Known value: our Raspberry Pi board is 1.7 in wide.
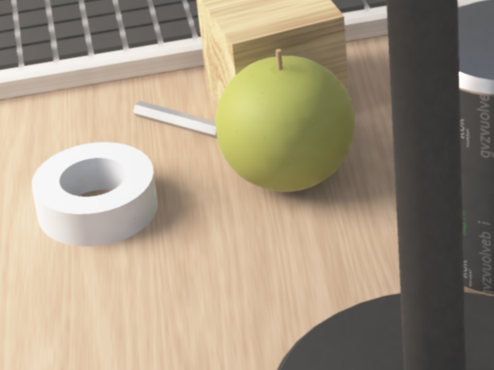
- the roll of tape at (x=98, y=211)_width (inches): 2.2
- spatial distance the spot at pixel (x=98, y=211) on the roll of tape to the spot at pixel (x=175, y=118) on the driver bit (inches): 3.9
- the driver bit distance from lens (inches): 33
